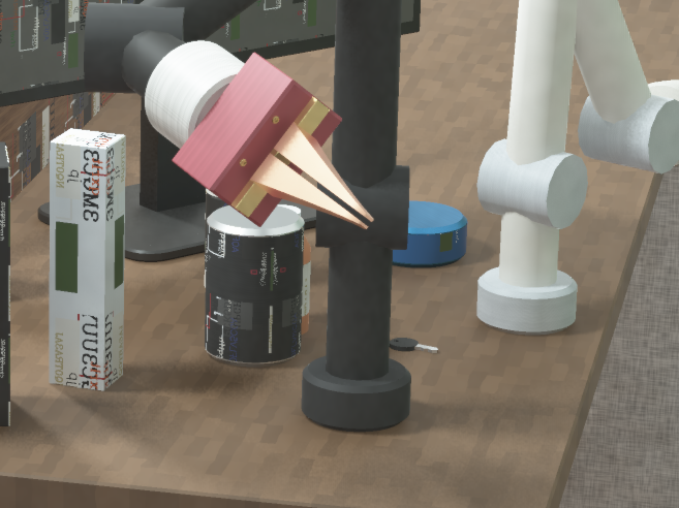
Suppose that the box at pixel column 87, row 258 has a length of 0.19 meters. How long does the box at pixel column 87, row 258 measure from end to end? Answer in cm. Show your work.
Actual size = 19.0 cm (your figure)
There's nothing to calculate: the length is 19.0 cm.
